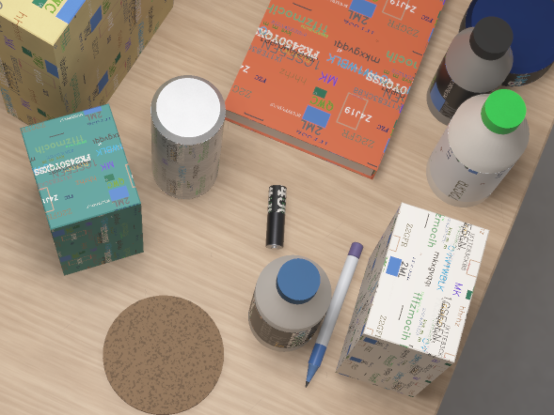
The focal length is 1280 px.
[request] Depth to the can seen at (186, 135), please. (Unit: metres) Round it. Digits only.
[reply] 0.9
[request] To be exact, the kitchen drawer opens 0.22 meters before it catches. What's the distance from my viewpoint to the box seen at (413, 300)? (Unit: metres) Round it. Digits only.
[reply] 0.86
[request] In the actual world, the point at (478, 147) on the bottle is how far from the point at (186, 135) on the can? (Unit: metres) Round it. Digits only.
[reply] 0.22
